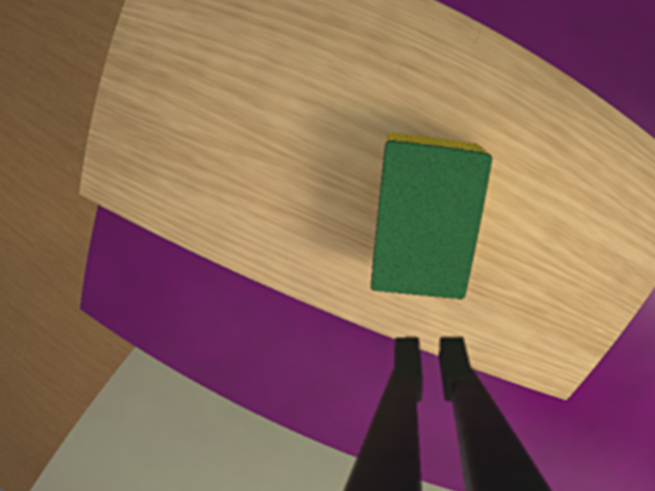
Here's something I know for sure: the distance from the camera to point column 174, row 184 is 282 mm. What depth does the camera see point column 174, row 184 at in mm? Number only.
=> 282
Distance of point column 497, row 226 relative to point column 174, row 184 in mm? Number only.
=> 227
